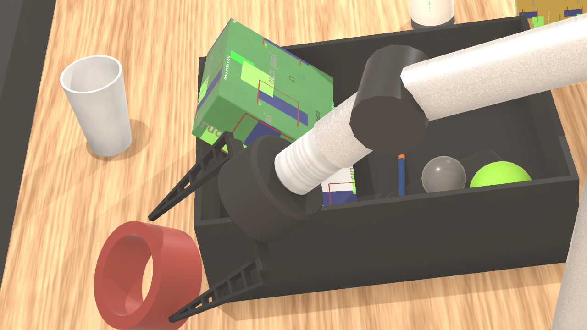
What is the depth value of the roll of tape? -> 119 cm
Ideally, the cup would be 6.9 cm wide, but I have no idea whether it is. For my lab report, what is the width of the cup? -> 6.7 cm
